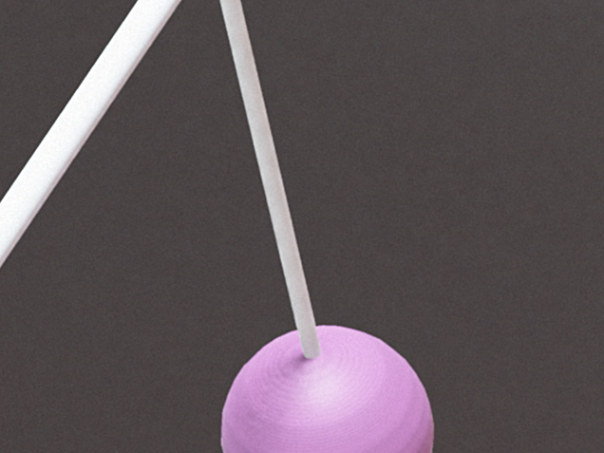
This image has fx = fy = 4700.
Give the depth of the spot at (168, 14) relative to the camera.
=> The depth of the spot at (168, 14) is 33.8 in.
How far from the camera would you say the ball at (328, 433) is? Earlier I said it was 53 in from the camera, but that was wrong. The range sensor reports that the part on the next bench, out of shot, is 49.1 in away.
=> The camera sees the ball at (328, 433) at a depth of 36.5 in.
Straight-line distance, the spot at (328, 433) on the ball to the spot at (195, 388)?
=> The direct distance between the spot at (328, 433) on the ball and the spot at (195, 388) works out to 24.4 in.
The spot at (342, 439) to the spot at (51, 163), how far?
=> Going straight from the spot at (342, 439) to the spot at (51, 163) covers 4.3 in.
